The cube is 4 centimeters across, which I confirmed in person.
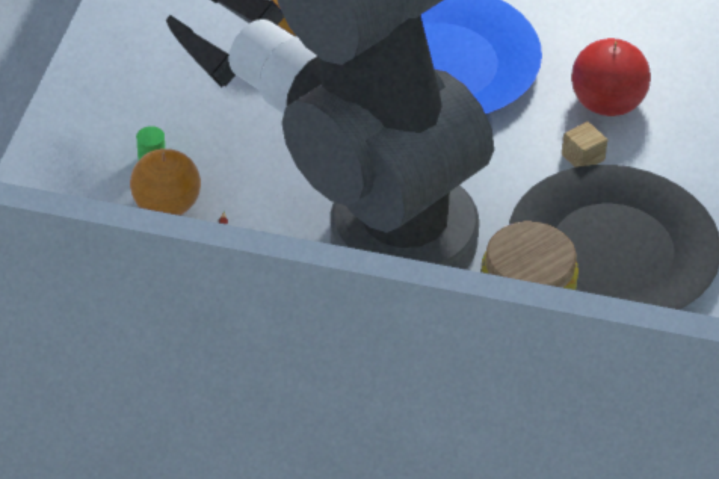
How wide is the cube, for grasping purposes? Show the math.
Actual span ≈ 4.0 cm (as stated)
So the width is 4.0 cm.
